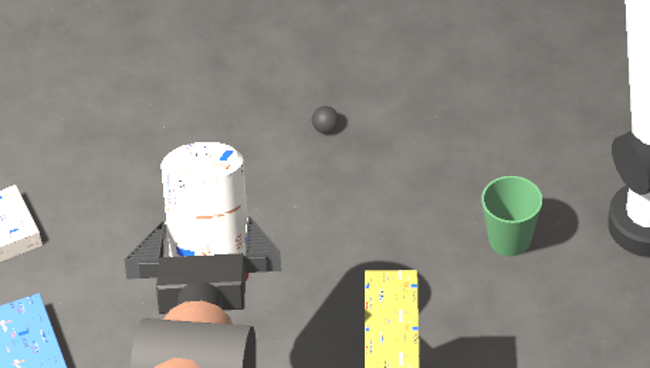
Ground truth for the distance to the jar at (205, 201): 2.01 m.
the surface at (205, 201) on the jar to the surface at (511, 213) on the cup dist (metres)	0.55
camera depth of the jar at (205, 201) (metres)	2.01
